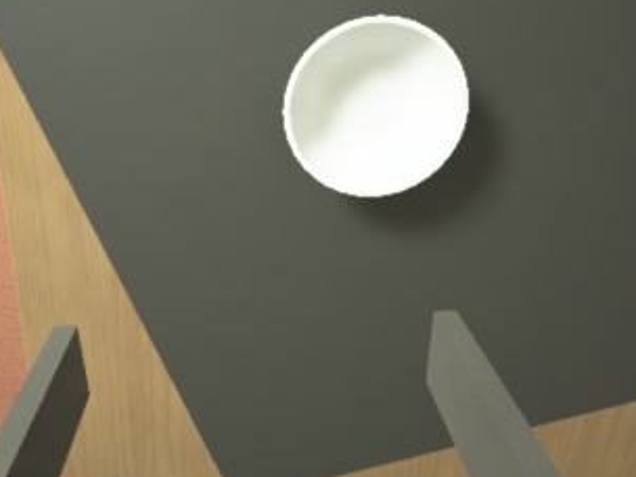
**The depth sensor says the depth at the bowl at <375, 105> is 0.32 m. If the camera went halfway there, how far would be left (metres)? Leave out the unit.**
0.16

